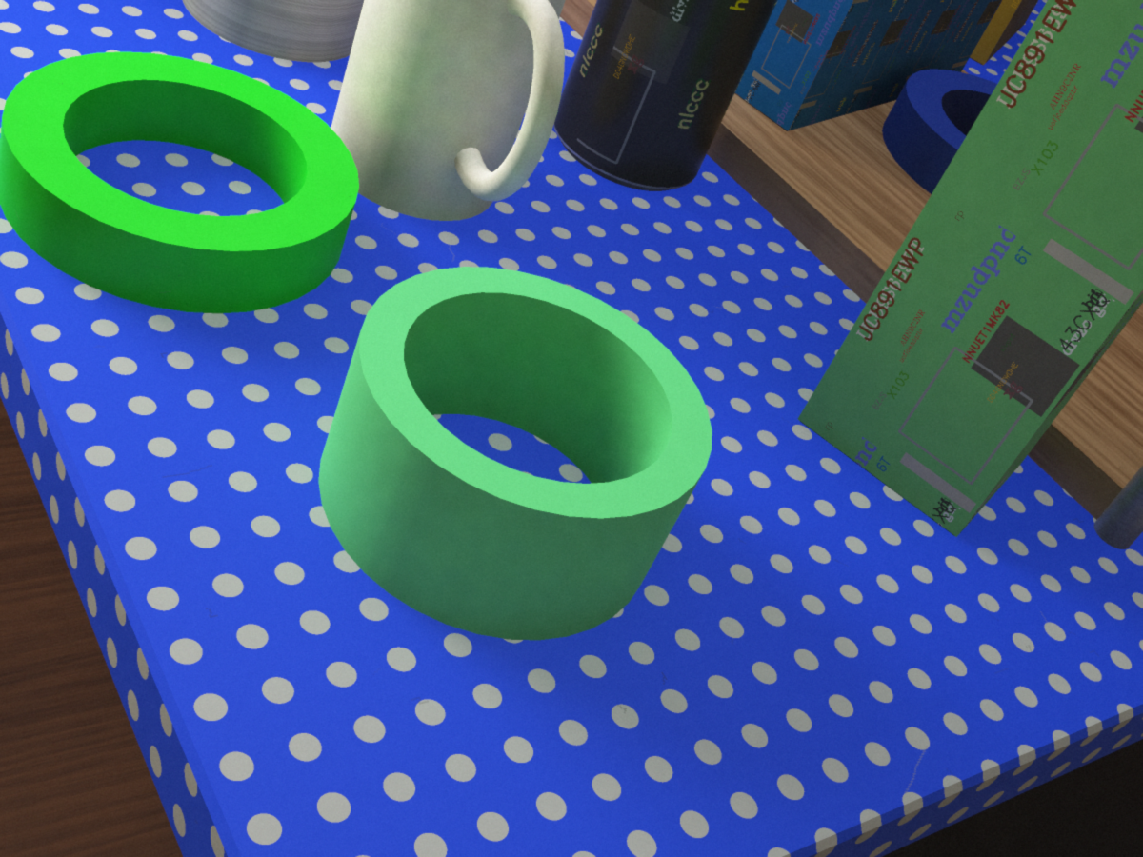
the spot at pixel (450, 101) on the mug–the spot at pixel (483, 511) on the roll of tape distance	0.19 metres
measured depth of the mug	0.47 metres
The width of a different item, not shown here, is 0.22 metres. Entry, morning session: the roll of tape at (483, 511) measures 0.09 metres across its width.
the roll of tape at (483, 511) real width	0.09 metres
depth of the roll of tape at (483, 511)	0.32 metres
